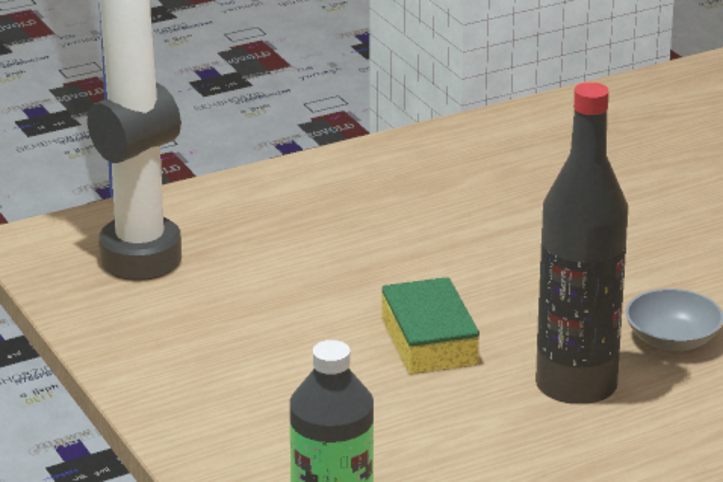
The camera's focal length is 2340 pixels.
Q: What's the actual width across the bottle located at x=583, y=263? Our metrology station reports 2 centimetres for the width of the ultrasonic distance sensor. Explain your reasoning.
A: Depth: about 207.0 cm
Opposite edges: (542, 240), (625, 245)
Apparent size = sqrt((625 - 542)^2 + (245 - 240)^2) = 83 px
Real size = depth * apparent size / focal length = 207.0 * 83 / 2340 = 7.3 cm
